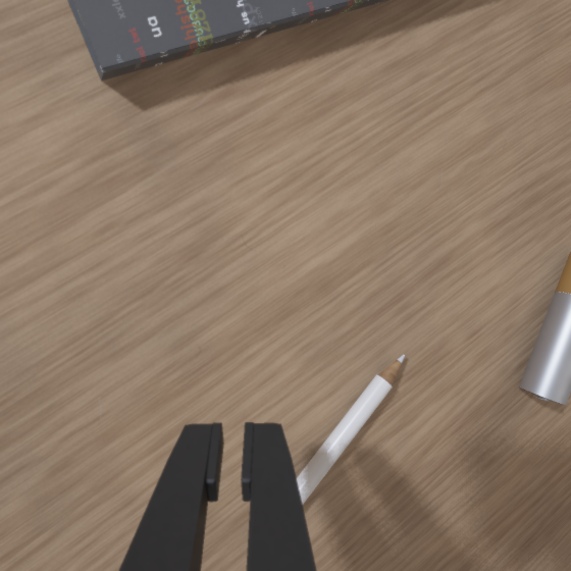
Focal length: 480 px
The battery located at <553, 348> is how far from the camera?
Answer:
22.2 cm
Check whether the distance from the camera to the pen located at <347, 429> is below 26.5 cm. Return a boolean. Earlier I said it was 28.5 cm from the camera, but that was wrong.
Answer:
true
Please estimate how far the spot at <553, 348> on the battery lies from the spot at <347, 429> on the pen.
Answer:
10.7 cm
